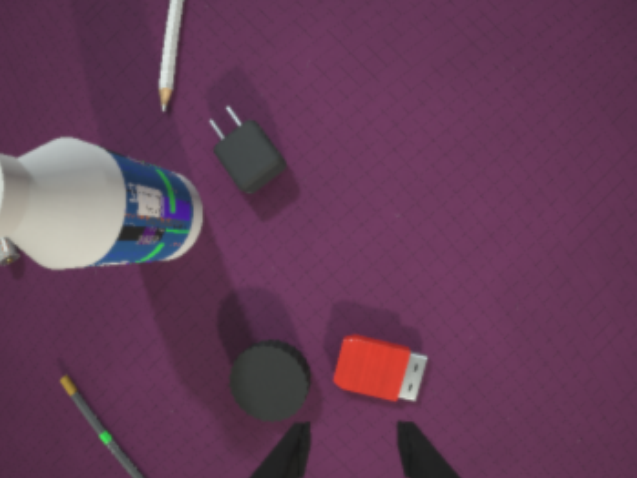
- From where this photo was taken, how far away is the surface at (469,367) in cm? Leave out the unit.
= 24.2
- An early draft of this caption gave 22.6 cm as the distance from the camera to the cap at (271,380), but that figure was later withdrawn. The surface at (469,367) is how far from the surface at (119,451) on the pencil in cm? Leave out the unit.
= 25.2
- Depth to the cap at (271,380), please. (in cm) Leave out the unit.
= 23.9
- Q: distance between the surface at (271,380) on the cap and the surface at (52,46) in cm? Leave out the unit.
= 31
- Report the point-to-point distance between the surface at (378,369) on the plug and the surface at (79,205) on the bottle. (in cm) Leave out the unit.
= 17.7
